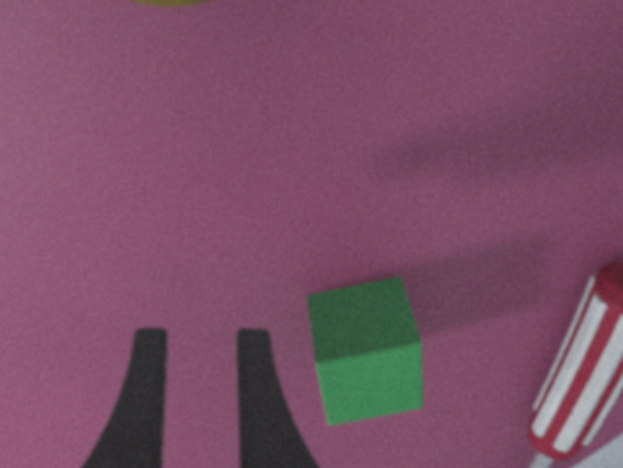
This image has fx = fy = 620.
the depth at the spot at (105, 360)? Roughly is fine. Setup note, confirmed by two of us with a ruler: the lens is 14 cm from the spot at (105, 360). 14 cm
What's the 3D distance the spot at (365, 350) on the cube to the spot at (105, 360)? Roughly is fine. 6 cm
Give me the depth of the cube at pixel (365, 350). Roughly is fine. 12 cm
